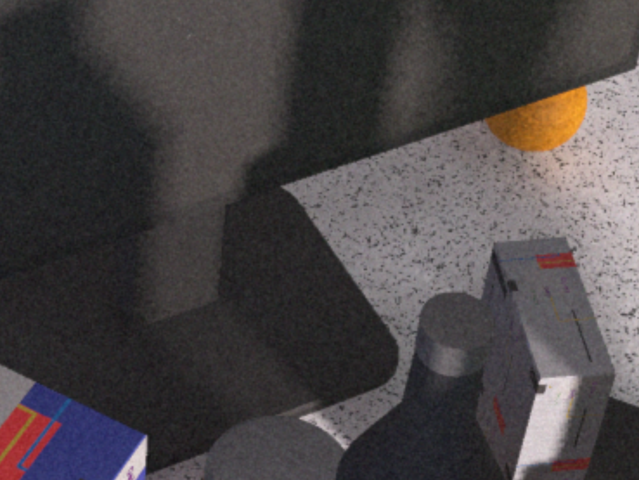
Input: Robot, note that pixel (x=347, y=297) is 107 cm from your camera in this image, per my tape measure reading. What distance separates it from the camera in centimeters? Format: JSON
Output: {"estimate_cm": 107}
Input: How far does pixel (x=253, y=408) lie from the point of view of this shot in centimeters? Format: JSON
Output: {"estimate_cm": 102}
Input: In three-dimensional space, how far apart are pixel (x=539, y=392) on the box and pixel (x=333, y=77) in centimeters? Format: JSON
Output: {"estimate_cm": 20}
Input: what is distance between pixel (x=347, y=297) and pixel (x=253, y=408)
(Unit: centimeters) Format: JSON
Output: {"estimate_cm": 9}
